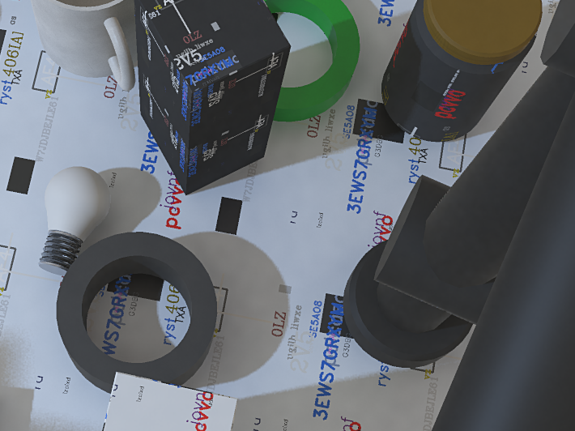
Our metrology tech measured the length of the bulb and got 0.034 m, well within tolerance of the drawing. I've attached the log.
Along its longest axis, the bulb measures 0.034 m.
